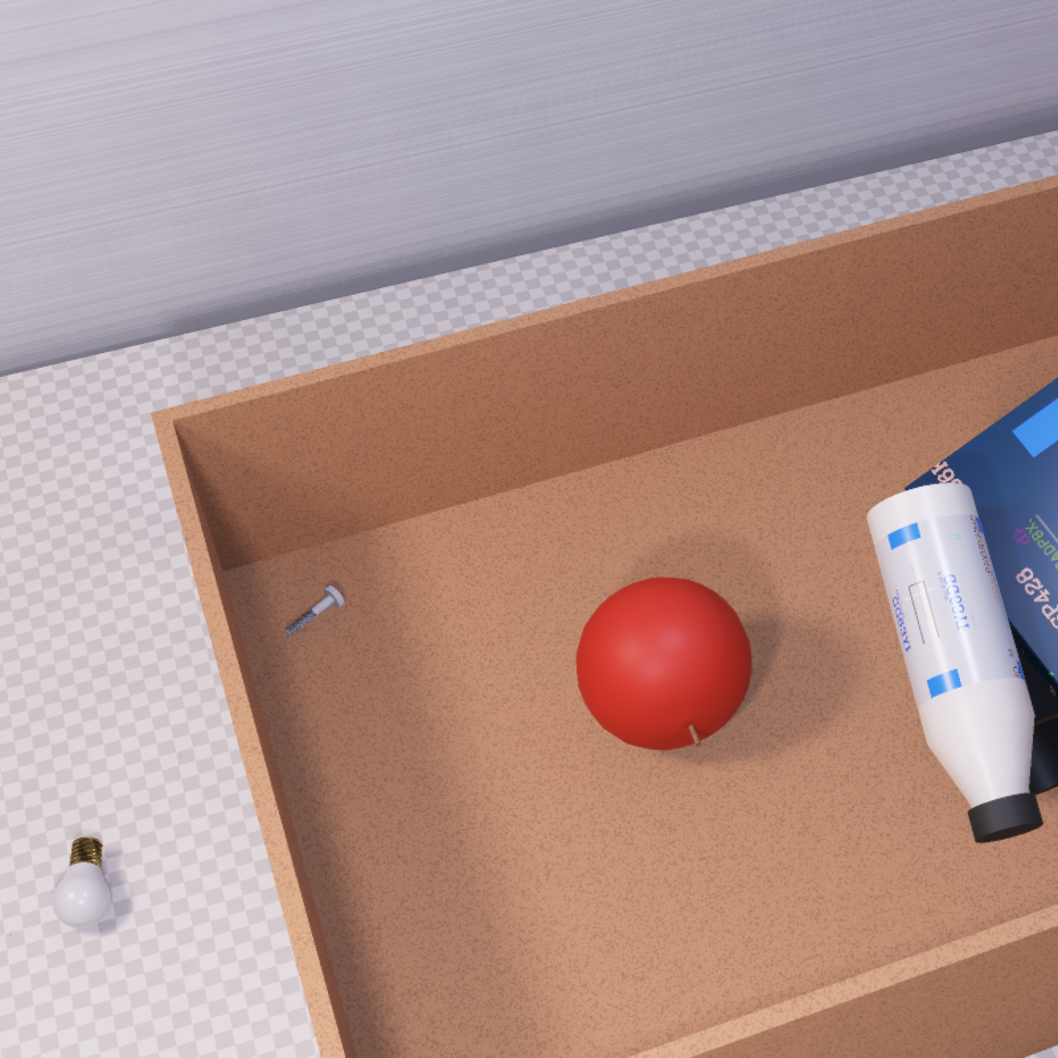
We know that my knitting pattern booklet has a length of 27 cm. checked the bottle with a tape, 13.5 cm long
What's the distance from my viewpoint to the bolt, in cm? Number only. 92.7
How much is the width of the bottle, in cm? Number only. 4
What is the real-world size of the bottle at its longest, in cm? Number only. 13.5
